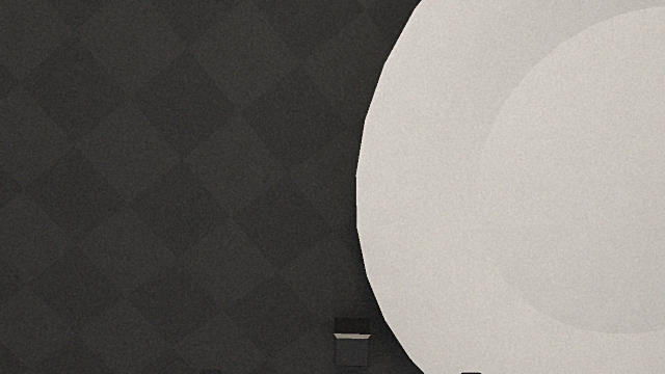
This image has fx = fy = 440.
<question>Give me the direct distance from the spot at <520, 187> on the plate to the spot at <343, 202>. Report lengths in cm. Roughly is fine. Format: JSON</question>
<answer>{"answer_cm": 8}</answer>
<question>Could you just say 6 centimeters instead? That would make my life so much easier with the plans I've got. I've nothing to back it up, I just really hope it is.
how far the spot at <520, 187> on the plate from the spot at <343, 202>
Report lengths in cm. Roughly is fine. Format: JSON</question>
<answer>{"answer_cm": 8}</answer>
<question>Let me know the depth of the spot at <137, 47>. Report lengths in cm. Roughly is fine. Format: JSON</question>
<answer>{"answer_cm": 19}</answer>
